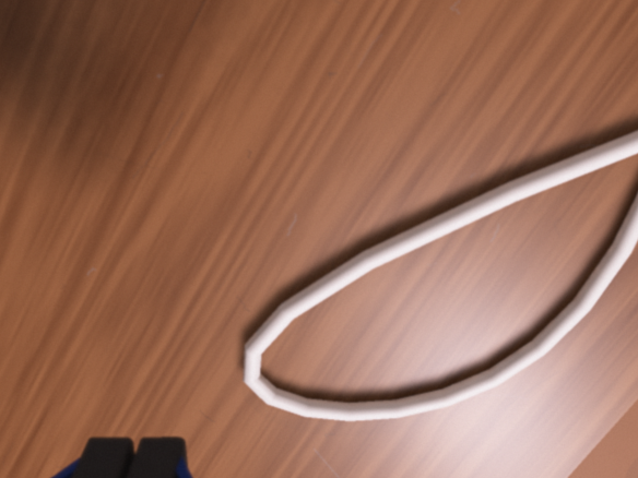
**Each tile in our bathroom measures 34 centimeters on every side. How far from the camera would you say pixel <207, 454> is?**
19.6 centimeters, roughly.

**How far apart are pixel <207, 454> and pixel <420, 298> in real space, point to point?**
Somewhere around 7.1 centimeters.

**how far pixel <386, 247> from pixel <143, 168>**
My estimate is 5.7 centimeters.

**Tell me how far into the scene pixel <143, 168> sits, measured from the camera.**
Estimated at 16.2 centimeters.

